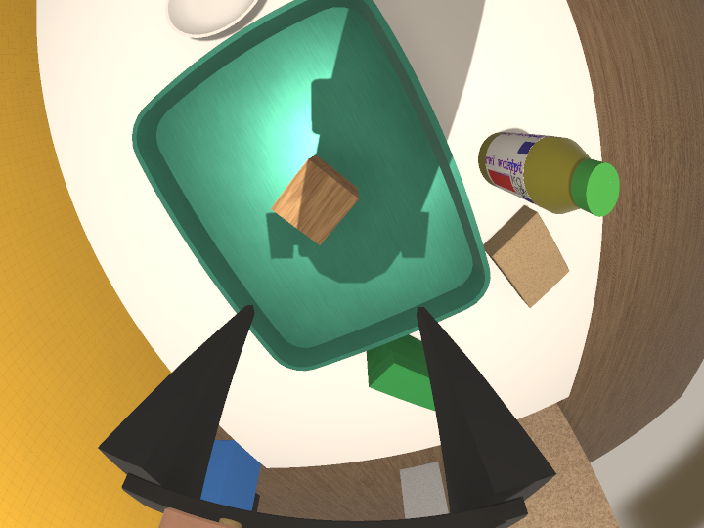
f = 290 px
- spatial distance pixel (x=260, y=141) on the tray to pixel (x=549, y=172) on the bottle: 20.8 cm
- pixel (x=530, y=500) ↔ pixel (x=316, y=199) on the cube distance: 129.1 cm
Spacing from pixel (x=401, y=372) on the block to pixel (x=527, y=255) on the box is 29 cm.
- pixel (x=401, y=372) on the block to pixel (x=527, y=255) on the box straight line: 29 cm
